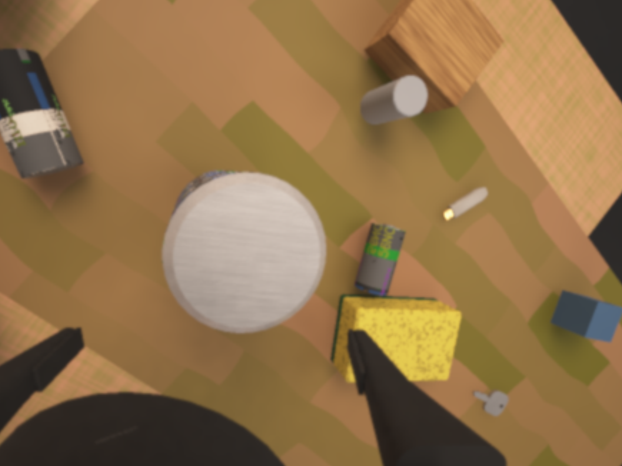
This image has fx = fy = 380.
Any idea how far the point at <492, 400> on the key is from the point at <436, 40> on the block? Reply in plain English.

Approximately 0.317 meters.

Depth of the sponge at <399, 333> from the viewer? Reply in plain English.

Roughly 0.28 meters.

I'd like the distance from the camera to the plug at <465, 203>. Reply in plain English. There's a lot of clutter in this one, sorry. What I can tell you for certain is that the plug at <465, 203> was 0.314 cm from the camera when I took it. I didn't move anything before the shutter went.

0.314 cm can't be right. It looks like about 0.314 meters.

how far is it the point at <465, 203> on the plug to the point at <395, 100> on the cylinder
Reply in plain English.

About 0.121 meters apart.

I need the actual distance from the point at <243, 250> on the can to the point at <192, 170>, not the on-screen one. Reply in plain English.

About 0.127 meters, straight-line.

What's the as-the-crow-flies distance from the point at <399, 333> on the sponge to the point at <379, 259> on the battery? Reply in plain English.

Looks like 0.057 meters.

